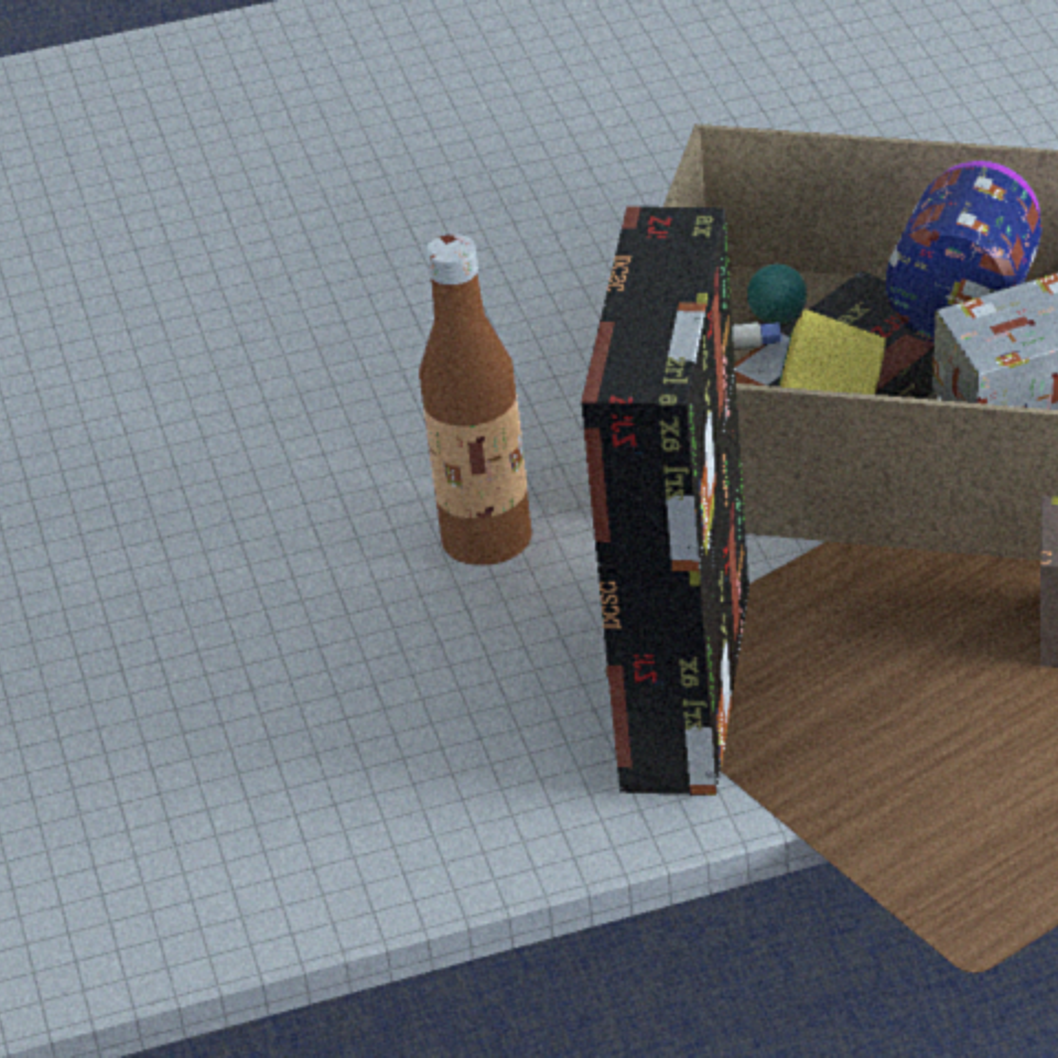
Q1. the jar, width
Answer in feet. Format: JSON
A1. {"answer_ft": 0.3}

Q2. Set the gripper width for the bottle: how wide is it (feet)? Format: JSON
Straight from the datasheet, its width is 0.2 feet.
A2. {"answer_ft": 0.2}

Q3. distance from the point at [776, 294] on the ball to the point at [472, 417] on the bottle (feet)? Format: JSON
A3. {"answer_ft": 1.1}

